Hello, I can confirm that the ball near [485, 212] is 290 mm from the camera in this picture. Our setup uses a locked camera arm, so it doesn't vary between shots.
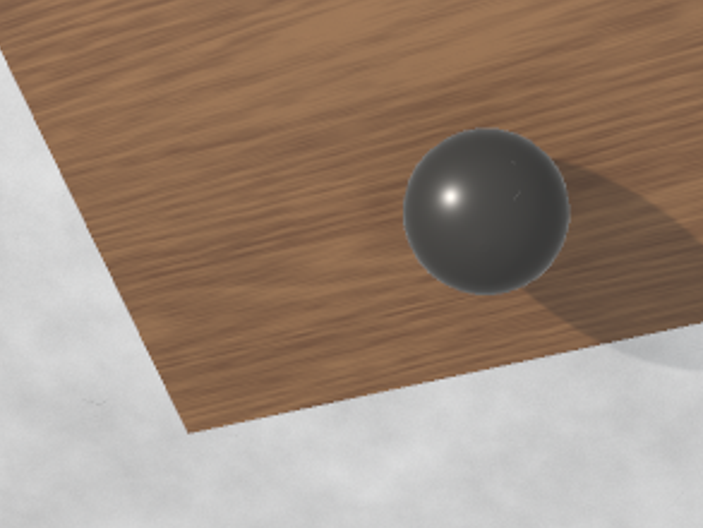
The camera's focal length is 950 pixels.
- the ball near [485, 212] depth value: 290 mm
